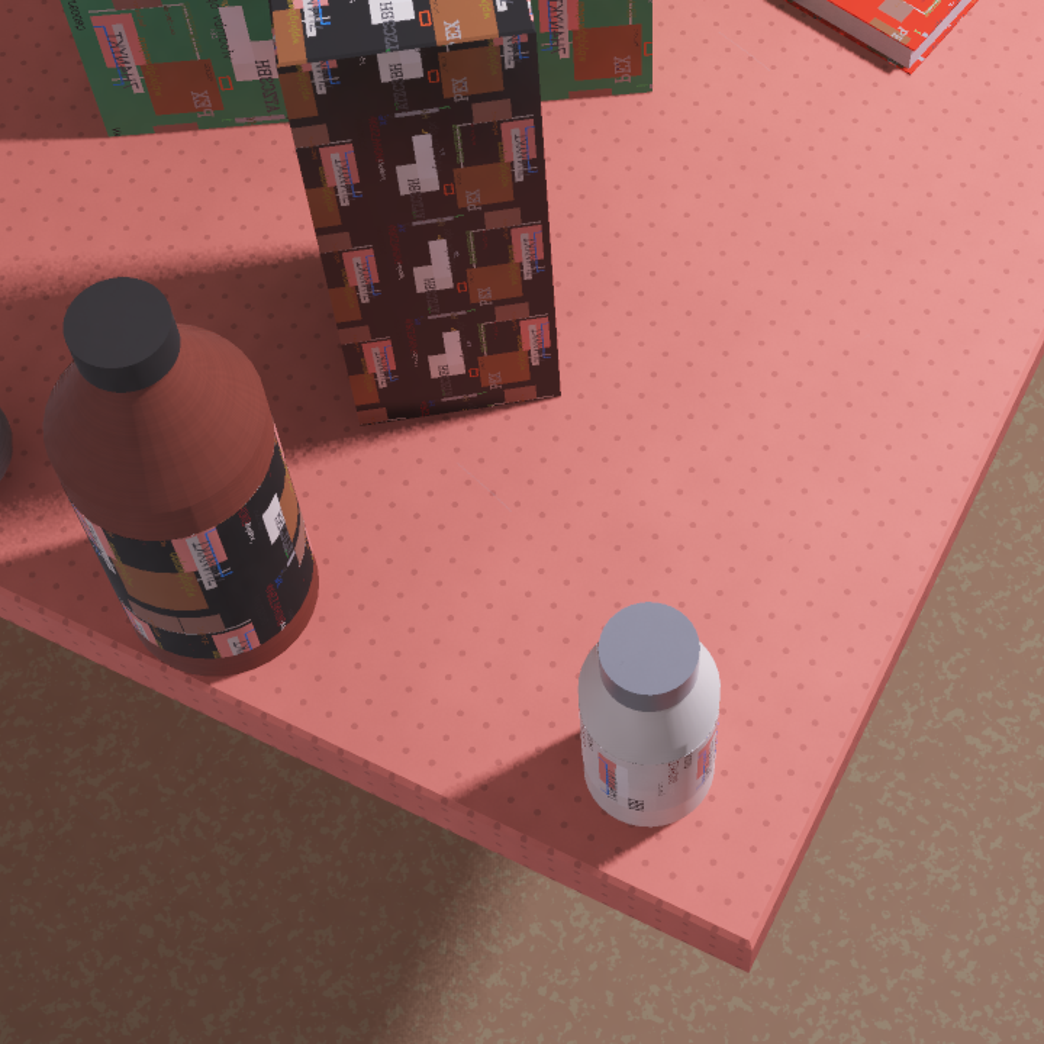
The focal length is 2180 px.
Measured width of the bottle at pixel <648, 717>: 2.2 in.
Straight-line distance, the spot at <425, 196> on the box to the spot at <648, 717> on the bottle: 9.2 in.
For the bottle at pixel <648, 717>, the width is 2.2 in.
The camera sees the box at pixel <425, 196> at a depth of 35.4 in.
